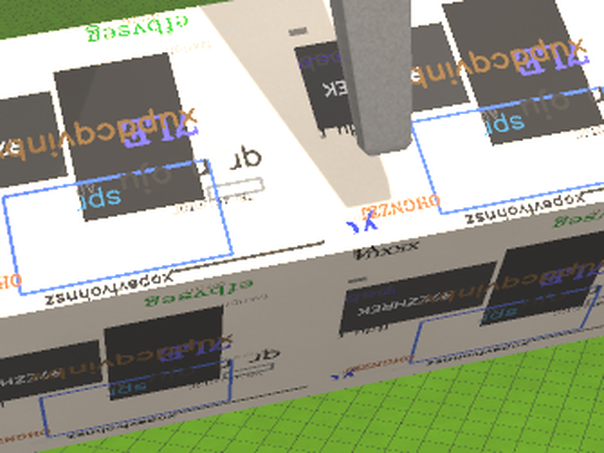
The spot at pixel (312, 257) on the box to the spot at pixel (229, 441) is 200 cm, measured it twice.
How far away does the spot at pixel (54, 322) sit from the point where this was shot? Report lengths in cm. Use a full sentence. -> The range from the camera to the spot at pixel (54, 322) is 34.6 cm.
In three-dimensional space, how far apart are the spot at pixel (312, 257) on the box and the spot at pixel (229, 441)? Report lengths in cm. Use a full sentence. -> The direct distance between the spot at pixel (312, 257) on the box and the spot at pixel (229, 441) works out to 200 cm.
